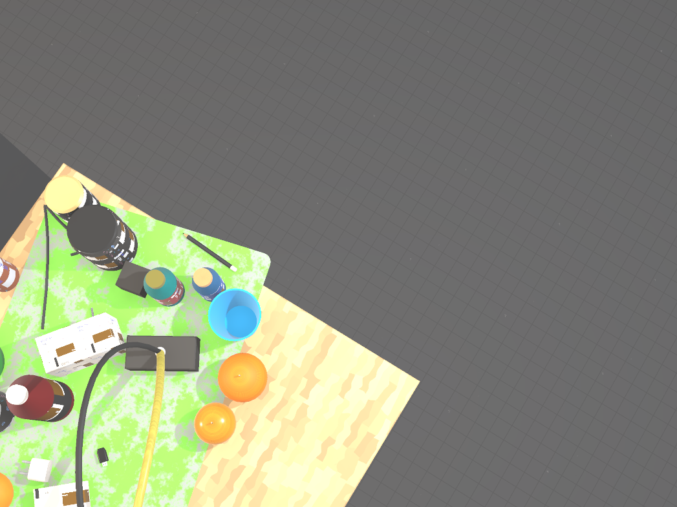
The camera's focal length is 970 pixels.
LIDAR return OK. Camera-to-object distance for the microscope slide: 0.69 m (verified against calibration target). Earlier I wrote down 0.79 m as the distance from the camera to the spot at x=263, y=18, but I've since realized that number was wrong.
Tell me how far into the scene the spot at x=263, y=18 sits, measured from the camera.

Relative to the camera, the spot at x=263, y=18 sits at a depth of 2.83 m.

